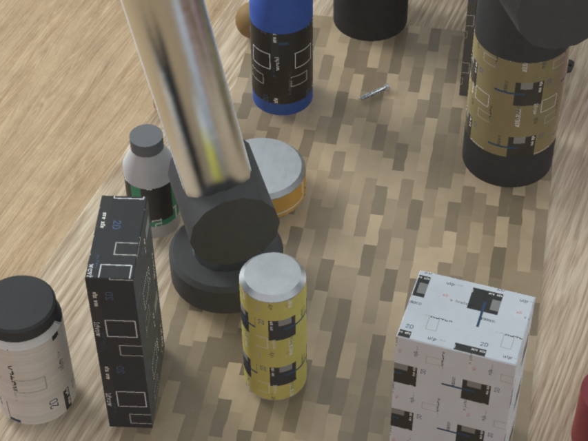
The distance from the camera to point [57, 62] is 286 centimetres.
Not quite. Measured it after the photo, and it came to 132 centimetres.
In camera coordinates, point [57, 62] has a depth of 132 centimetres.
